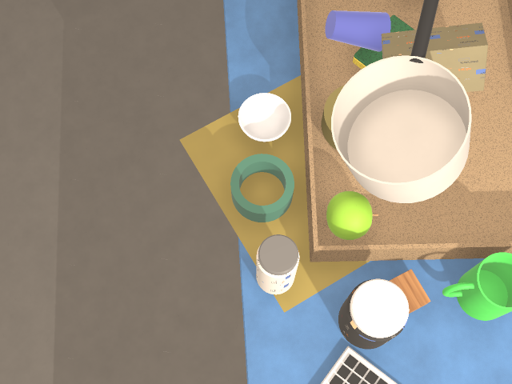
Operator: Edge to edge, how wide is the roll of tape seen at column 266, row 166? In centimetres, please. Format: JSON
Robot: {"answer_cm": 10.2}
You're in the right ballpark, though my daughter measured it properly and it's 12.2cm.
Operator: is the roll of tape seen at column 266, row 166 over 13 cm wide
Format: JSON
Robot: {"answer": false}
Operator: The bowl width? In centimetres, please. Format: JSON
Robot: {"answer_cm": 10.7}
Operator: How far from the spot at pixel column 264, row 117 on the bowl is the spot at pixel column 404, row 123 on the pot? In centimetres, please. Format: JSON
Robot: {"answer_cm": 29.1}
